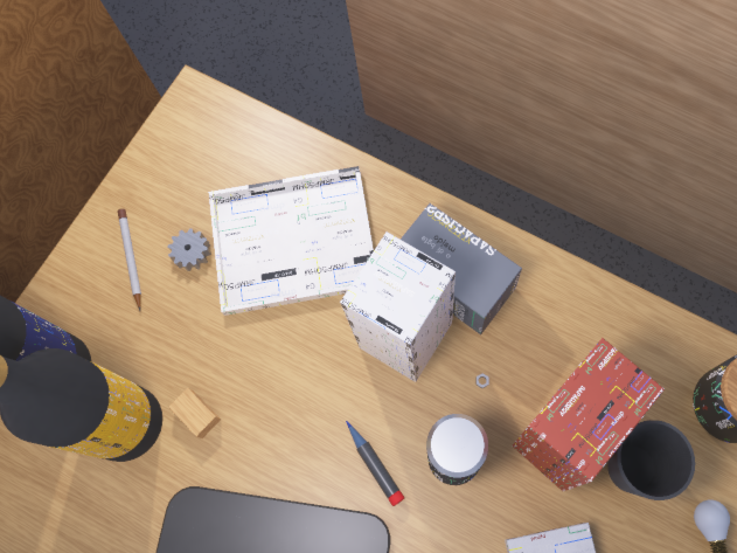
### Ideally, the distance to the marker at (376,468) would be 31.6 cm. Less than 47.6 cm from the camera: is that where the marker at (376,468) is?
No.

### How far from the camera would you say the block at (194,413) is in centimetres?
87.4 cm.

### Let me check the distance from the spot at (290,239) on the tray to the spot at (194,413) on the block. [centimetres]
20.6 cm.

